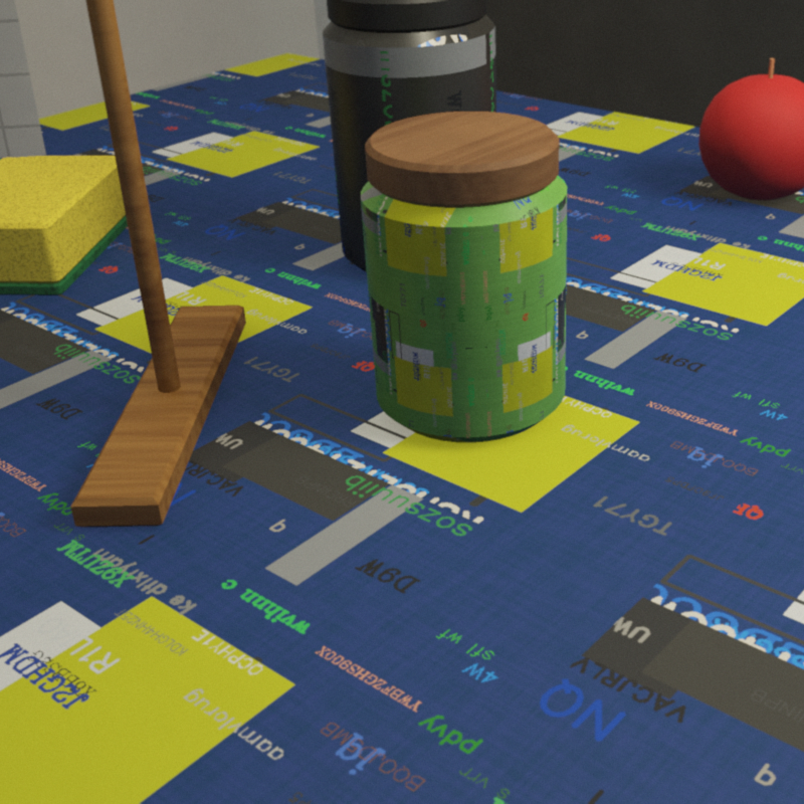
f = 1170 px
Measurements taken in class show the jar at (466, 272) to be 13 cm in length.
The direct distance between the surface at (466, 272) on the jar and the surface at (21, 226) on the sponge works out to 28 cm.
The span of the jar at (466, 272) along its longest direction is 13 cm.
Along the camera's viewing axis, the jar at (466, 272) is 43 cm out.
